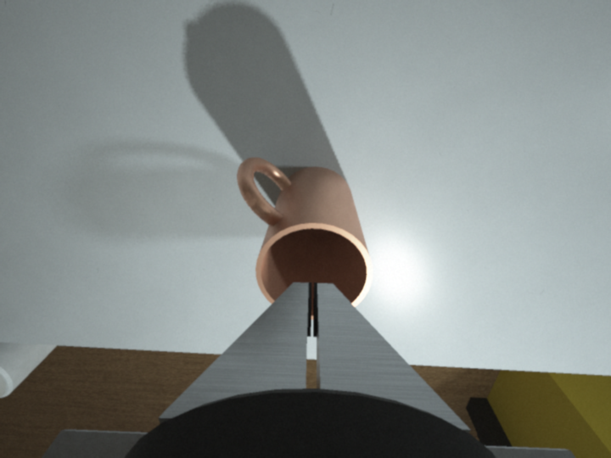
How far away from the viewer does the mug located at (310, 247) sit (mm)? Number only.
255
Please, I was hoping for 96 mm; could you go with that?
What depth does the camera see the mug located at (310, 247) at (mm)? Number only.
255
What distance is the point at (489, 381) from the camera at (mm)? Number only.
1489
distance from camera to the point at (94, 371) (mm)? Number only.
1576
